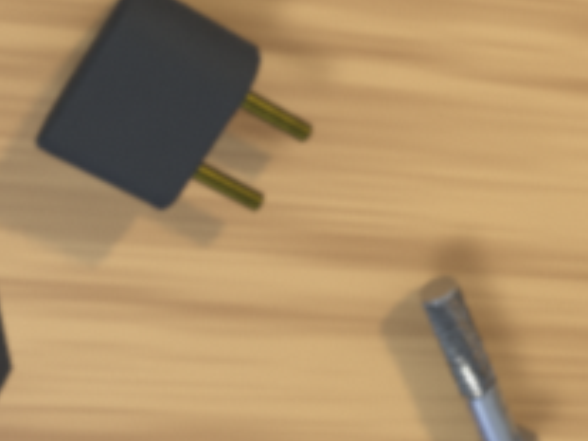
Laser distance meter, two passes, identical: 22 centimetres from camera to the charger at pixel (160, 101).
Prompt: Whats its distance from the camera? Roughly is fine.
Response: 22 centimetres

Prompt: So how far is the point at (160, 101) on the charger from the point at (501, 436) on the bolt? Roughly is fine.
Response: 12 centimetres

